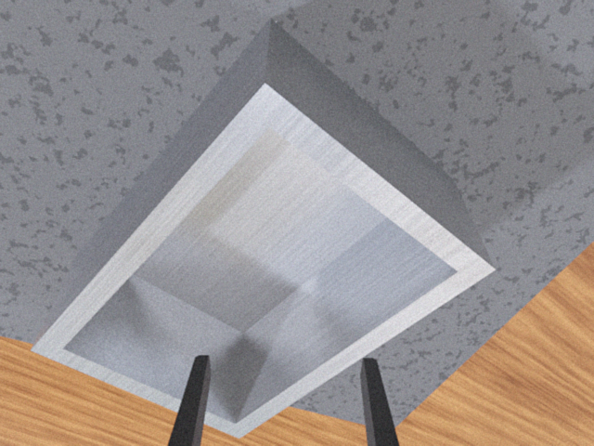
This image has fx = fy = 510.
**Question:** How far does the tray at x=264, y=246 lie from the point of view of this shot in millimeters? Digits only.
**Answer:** 200

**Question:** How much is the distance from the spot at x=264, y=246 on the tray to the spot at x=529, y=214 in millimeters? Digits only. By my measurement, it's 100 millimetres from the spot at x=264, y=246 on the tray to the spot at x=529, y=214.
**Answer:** 100

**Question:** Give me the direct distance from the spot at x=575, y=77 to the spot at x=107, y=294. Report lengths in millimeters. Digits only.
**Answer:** 156

